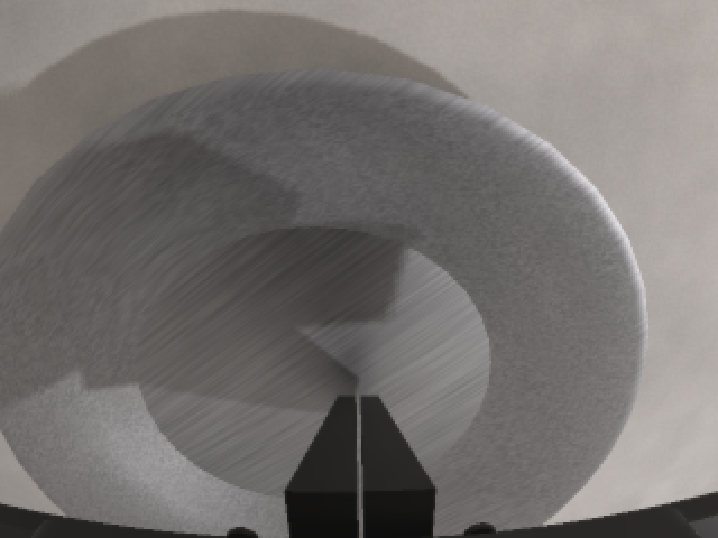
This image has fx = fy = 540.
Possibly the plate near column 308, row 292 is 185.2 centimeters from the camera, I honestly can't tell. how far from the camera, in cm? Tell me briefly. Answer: The depth of the plate near column 308, row 292 is 12.4 centimeters.
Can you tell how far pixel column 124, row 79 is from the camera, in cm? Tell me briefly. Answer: Seen from the camera, pixel column 124, row 79 lies at a depth of 10.1 centimeters.
